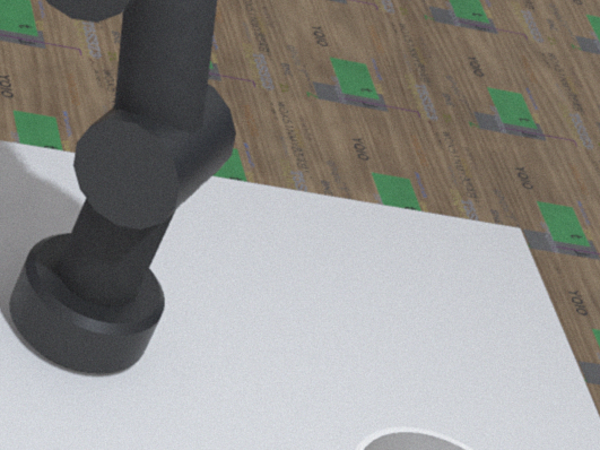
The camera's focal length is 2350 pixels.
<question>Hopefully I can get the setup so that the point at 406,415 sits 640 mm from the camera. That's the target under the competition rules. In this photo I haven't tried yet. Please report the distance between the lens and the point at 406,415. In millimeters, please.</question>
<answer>1244</answer>
